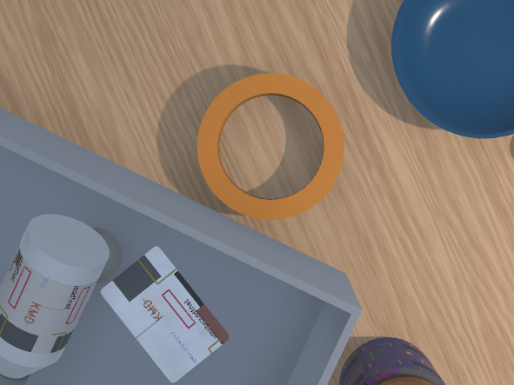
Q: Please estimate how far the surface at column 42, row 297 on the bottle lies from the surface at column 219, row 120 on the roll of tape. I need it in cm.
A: They're about 17.5 cm apart.
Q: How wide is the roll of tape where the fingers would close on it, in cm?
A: 10.4 cm, roughly.
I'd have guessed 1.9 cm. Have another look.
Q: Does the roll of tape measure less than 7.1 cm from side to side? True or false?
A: False.
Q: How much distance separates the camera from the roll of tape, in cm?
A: Roughly 81.6 cm from the viewpoint.
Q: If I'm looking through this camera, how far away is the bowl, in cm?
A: Looks like 83.9 cm.
